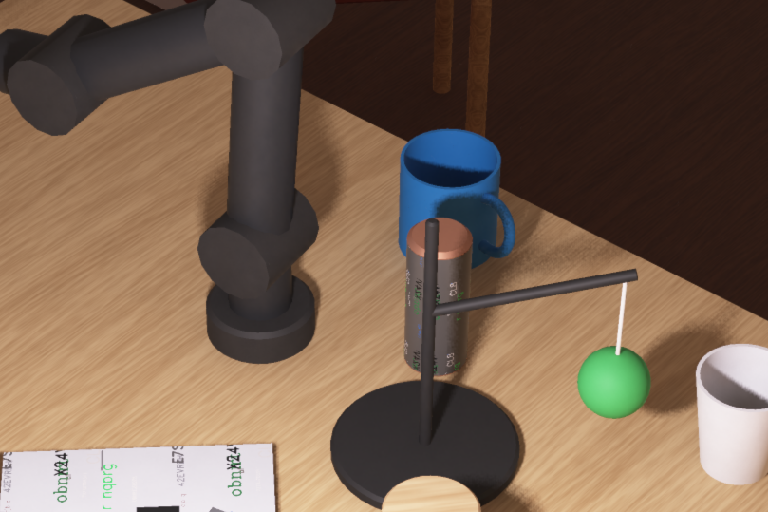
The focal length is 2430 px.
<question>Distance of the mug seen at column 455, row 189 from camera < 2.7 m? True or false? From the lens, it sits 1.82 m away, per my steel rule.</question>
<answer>true</answer>
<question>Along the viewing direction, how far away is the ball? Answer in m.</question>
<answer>Depth: 1.64 m.</answer>
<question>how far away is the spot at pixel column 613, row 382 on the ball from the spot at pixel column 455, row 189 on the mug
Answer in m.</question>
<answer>It comes to 0.25 m.</answer>
